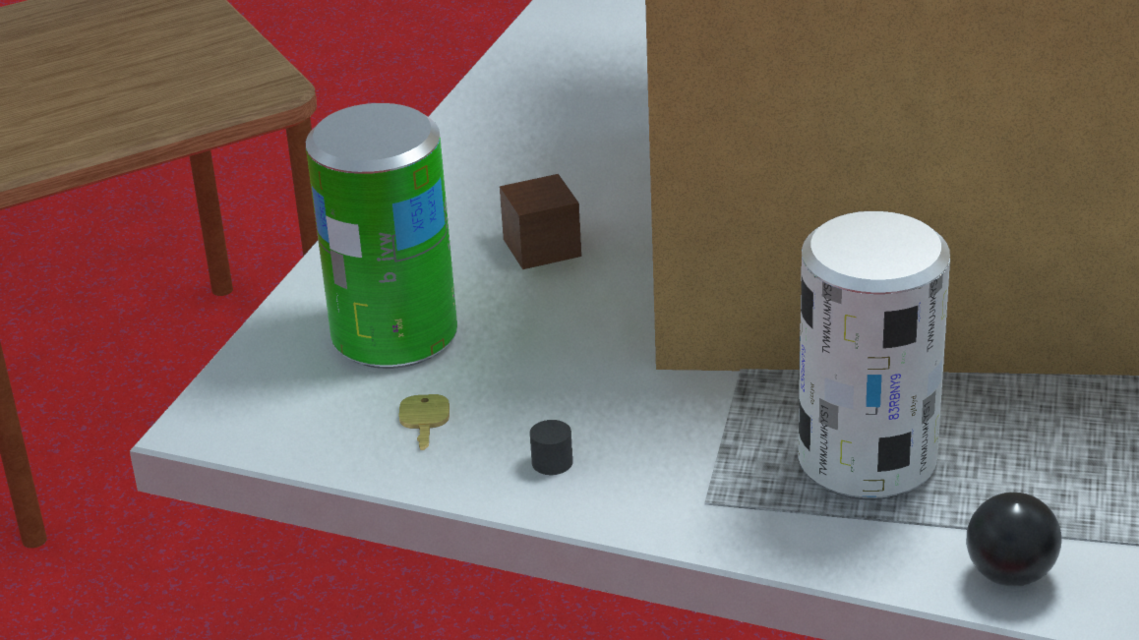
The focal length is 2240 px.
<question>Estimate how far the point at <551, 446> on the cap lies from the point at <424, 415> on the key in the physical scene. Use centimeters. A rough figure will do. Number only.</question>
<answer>8</answer>
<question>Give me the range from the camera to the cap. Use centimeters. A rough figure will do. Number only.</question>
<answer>106</answer>
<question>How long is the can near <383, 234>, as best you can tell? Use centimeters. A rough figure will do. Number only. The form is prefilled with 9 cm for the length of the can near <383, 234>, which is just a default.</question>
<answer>13</answer>
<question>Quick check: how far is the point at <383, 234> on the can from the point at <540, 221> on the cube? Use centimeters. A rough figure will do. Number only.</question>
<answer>13</answer>
